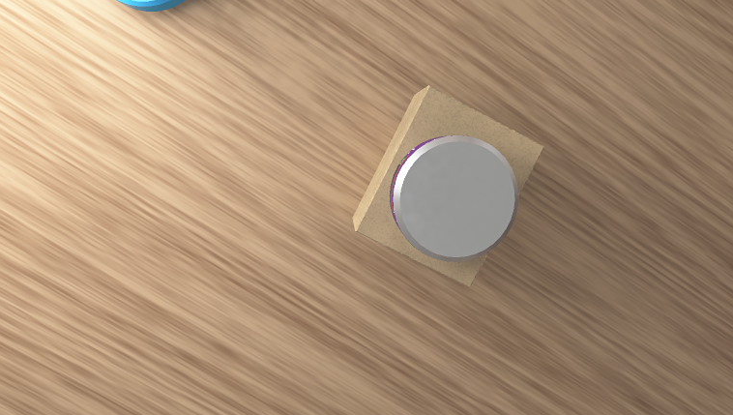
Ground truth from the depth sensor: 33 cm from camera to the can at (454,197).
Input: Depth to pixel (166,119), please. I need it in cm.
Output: 41.4
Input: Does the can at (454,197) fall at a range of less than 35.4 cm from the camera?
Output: Yes
